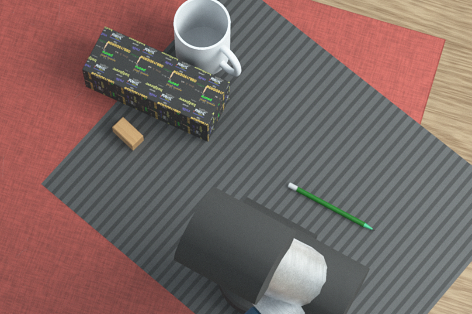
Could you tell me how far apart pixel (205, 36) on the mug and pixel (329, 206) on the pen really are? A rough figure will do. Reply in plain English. The segment joining pixel (205, 36) on the mug and pixel (329, 206) on the pen has a length of 0.3 m.
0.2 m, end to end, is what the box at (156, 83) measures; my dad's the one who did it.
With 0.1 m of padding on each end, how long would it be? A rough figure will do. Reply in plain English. Going by the figure you gave, it's 0.4 m.
